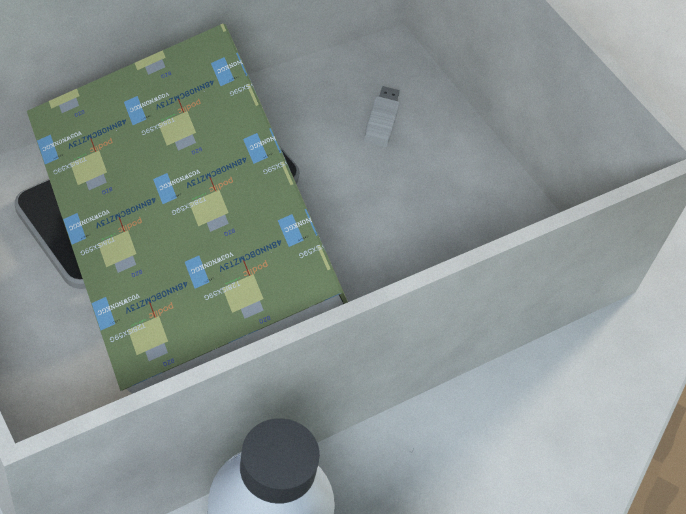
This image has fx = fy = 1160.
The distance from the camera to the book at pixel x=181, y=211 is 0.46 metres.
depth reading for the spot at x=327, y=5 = 0.59 metres
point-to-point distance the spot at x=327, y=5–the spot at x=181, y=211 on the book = 0.18 metres
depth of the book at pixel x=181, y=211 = 0.46 metres
